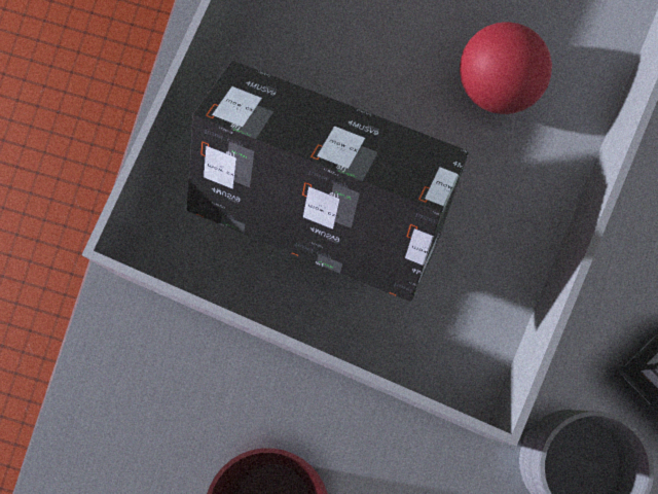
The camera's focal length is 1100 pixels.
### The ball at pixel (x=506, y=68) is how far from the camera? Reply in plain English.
Measured from the camera, the ball at pixel (x=506, y=68) is 0.774 metres away.

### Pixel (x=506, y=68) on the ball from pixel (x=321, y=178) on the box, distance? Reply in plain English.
The straight-line distance between pixel (x=506, y=68) on the ball and pixel (x=321, y=178) on the box is 0.182 metres.

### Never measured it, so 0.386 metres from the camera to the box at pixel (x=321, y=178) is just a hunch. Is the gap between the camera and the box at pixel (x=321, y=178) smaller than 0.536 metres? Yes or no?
no

